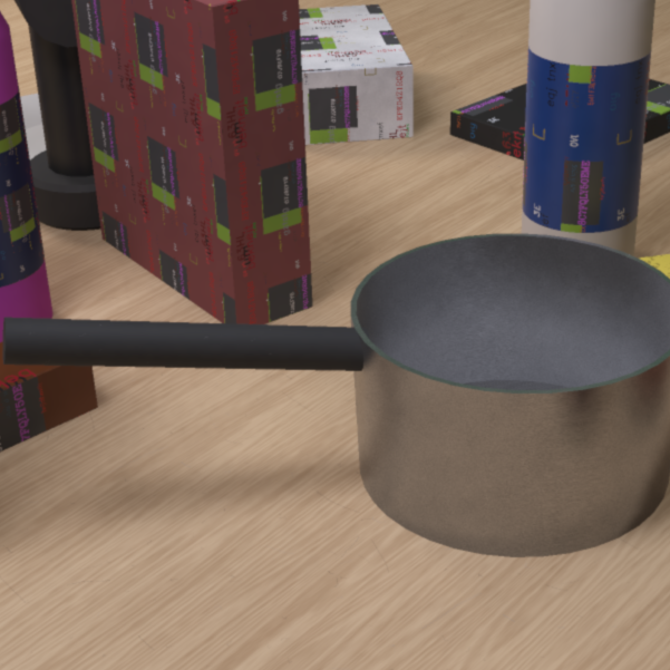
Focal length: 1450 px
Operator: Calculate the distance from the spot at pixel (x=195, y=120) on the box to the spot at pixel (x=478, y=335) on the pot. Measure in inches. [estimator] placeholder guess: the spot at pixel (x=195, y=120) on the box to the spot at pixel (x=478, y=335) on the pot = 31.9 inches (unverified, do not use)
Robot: Approximately 8.3 inches.
